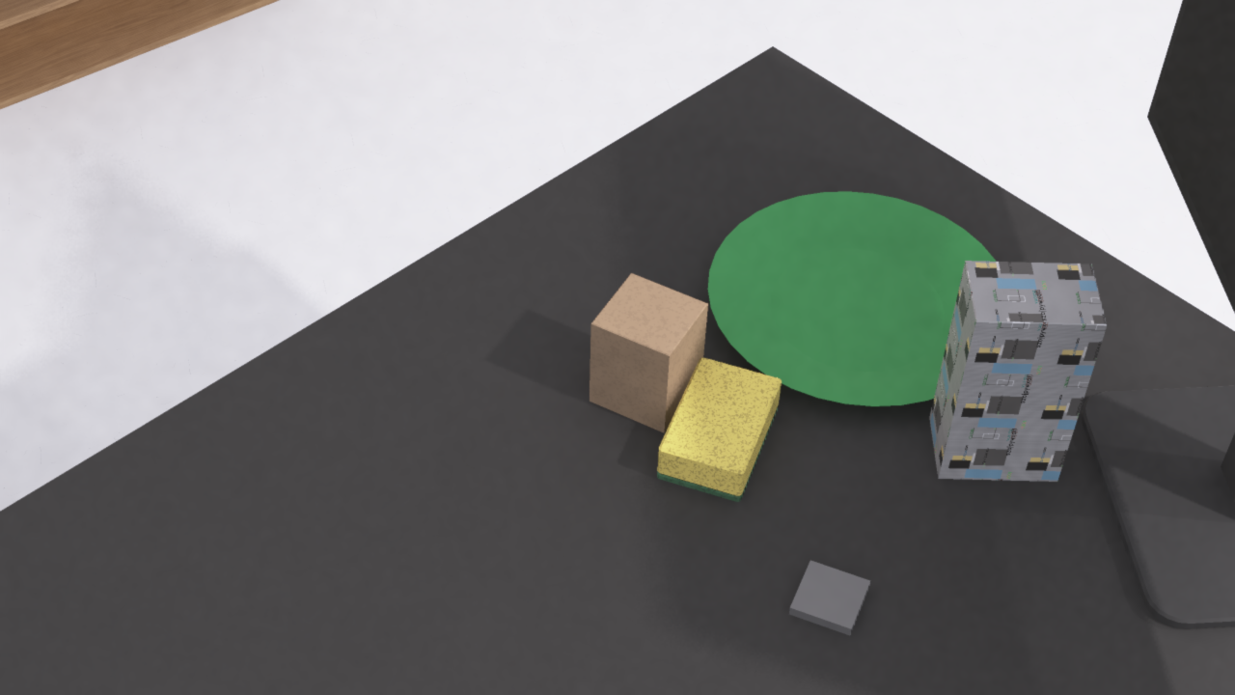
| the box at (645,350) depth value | 1.33m |
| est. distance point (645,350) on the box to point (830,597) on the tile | 0.22m |
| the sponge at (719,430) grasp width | 0.07m |
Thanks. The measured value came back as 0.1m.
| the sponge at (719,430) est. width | 0.1m |
